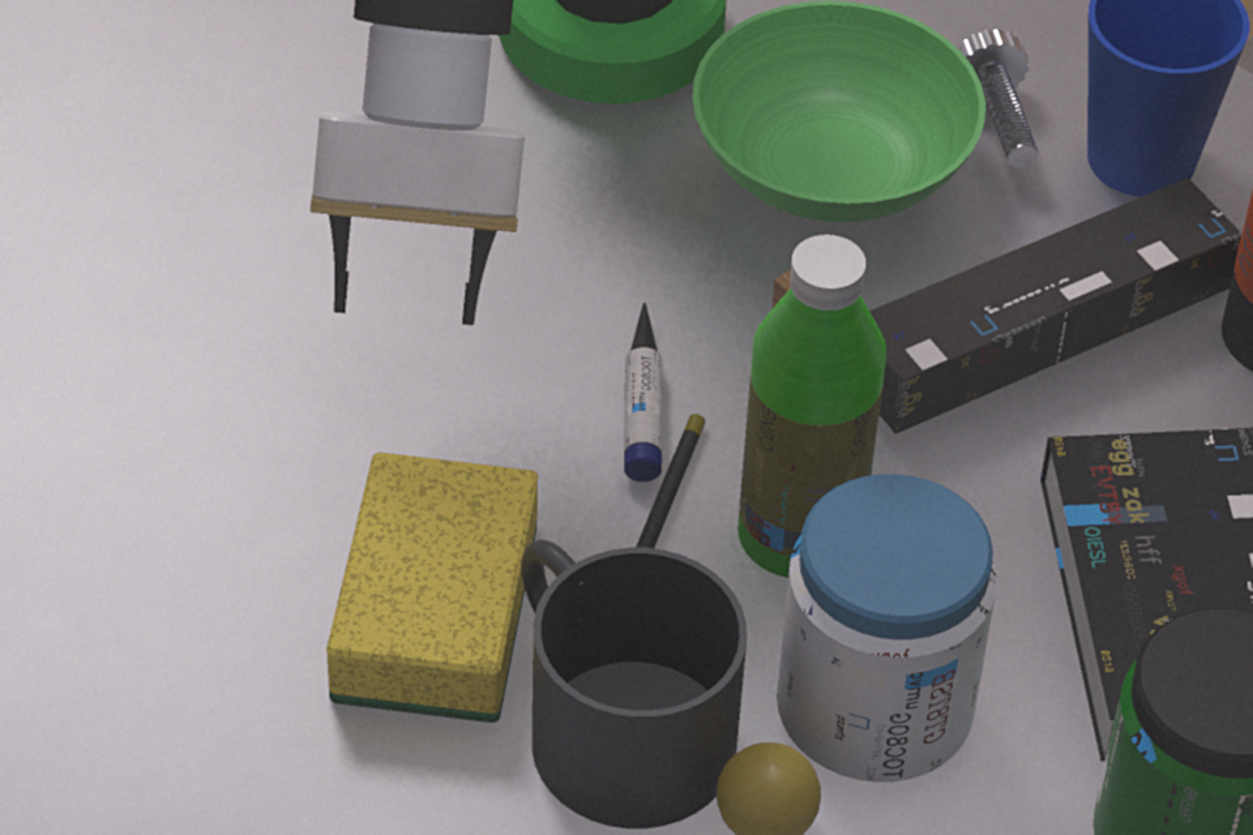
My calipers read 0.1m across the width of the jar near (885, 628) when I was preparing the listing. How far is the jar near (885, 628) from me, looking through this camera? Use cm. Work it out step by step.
Real size ≈ 10.0 cm, as given
Endpoints: (785, 615), (987, 640)
Size in the image = √((987 - 785)² + (640 - 615)²) = 204 px
Focal length ≈ 3490 px
Depth = focal length × real size / size in the image = 3490 × 10.0 / 204 = 171.1 cm
